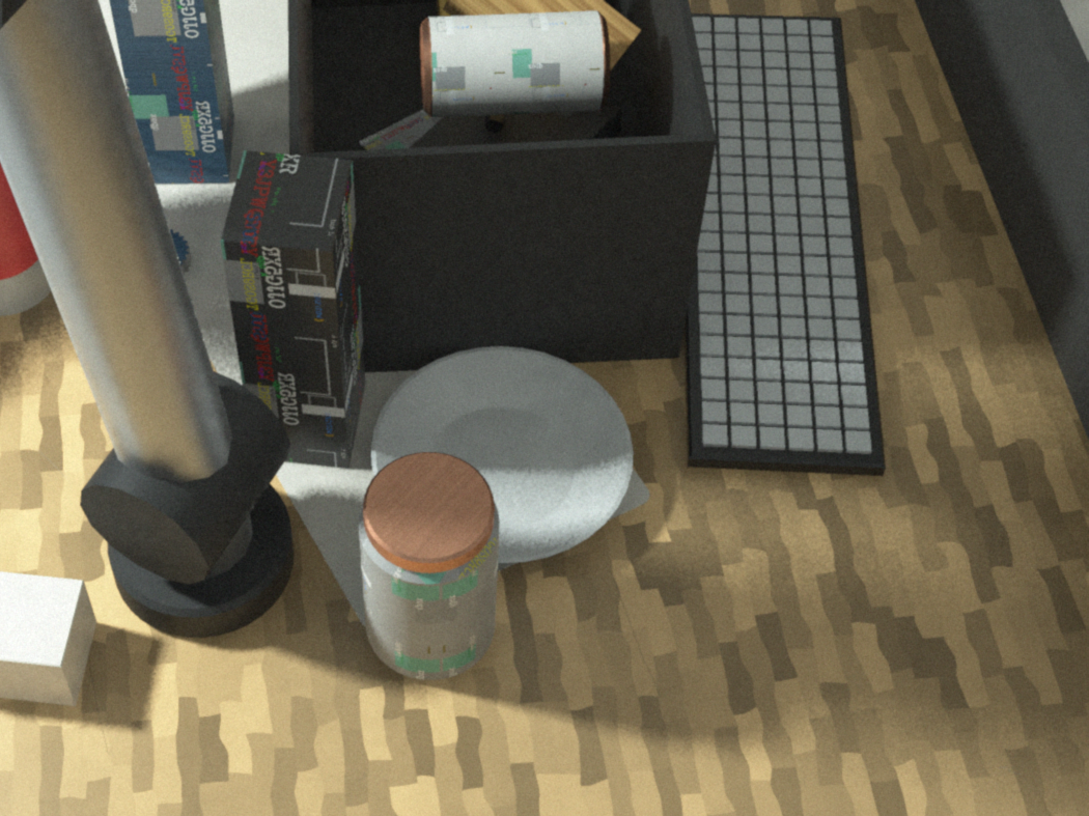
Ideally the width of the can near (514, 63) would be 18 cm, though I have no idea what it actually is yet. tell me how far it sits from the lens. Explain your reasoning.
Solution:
True size ≈ 6.5 cm
Opposite edges: (513, 13), (517, 113)
Size in the image = √((517 - 513)² + (113 - 13)²) = 100 px
Focal length ≈ 1840 px
Depth = focal length · true size / size in the image = 1840 · 6.5 / 100 = 119.6 cm
